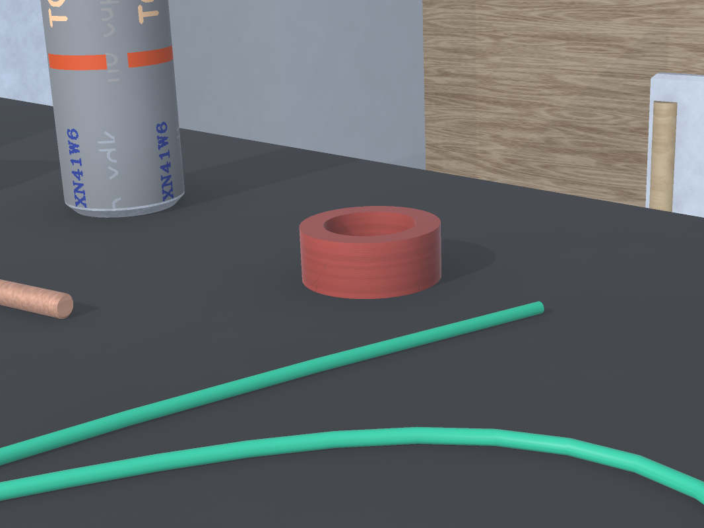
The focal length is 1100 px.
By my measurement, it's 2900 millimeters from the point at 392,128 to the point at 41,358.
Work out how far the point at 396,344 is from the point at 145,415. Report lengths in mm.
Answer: 76 millimeters
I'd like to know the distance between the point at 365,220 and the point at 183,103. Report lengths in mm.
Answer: 2875 millimeters
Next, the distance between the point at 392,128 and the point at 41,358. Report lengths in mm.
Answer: 2900 millimeters
